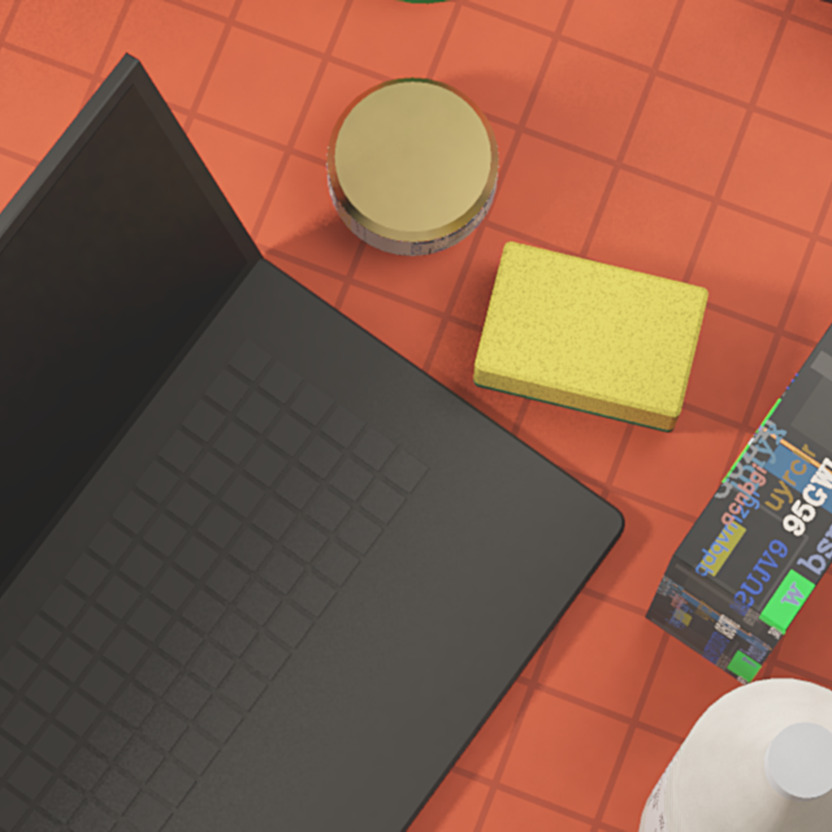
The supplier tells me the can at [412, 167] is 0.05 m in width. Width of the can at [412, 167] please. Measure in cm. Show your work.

Physical size ≈ 5.0 cm (from the question)
There's nothing to calculate: the width is 5.0 cm.
